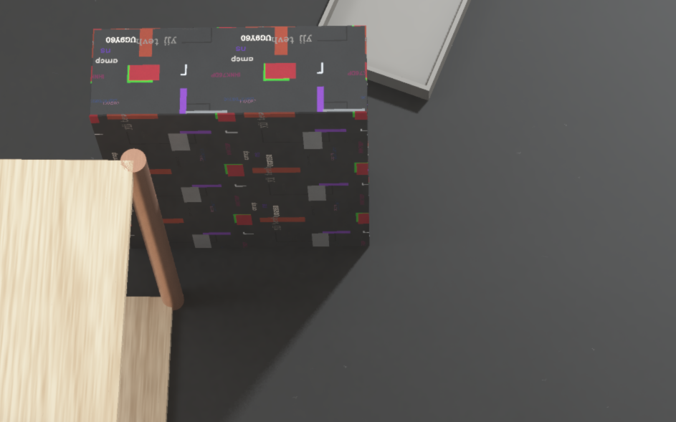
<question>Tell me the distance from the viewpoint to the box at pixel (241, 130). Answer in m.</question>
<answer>roughly 1.199 metres</answer>
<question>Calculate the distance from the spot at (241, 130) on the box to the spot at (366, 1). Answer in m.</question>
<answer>roughly 0.281 metres</answer>
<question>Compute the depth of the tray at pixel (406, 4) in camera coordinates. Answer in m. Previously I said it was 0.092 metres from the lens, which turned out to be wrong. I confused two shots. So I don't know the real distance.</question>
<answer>roughly 1.445 metres</answer>
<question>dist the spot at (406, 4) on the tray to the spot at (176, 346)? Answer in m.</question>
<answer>roughly 0.308 metres</answer>
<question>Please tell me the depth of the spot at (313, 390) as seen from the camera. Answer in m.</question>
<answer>roughly 1.336 metres</answer>
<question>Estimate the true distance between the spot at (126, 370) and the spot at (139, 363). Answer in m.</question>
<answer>roughly 0.01 metres</answer>
